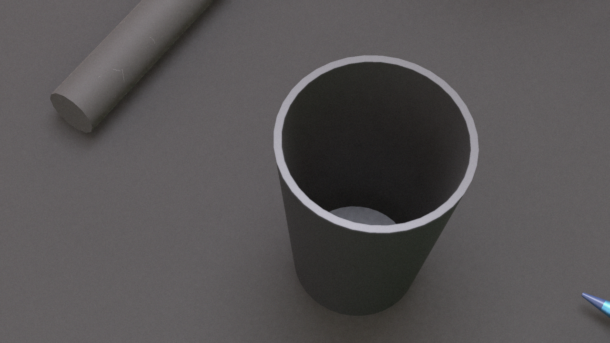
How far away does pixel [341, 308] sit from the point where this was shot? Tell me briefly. Around 607 millimetres.
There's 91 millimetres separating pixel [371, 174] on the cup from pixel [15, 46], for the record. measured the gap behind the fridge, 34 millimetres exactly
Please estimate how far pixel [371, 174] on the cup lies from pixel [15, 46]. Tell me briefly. 91 millimetres
